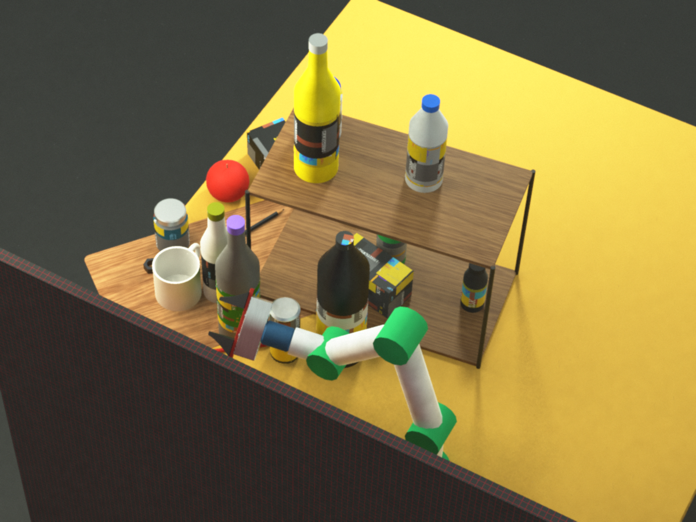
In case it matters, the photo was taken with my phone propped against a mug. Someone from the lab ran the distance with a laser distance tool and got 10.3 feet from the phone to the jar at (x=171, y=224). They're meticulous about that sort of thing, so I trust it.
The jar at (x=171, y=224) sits 10.3 feet from the camera.
